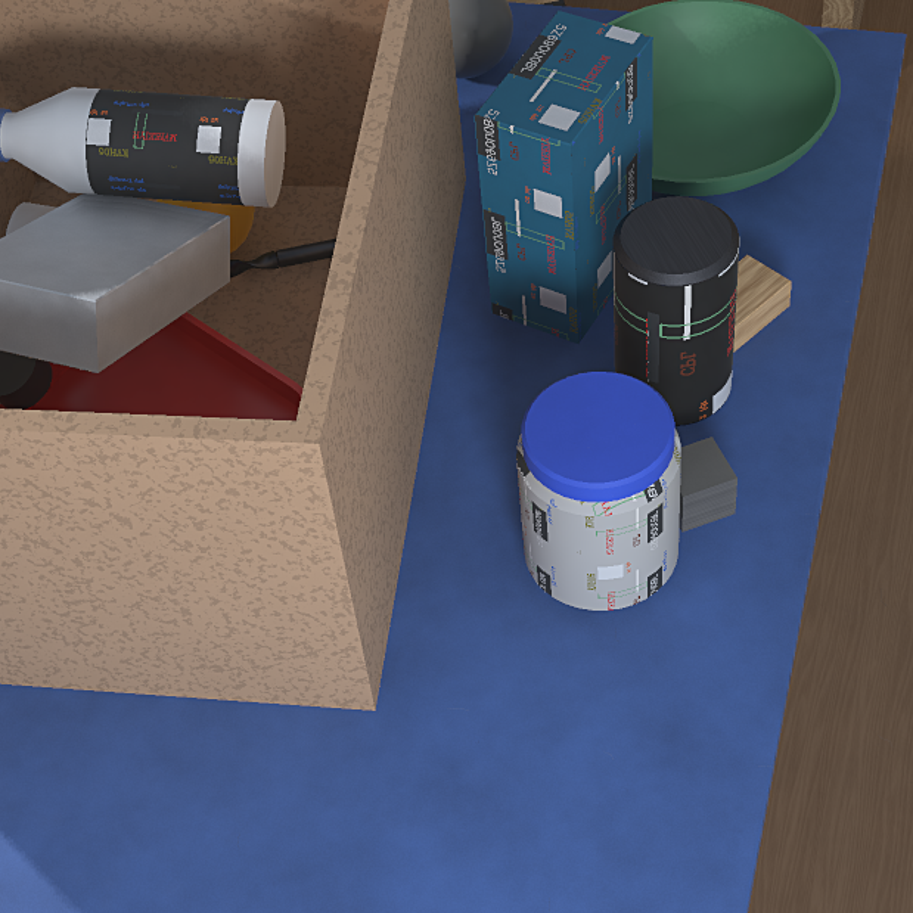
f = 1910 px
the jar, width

3.1 inches

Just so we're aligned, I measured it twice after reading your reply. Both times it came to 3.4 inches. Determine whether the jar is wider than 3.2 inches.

Yep

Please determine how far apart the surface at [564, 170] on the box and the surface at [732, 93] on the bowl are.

11.5 inches

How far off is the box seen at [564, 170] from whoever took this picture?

44.1 inches

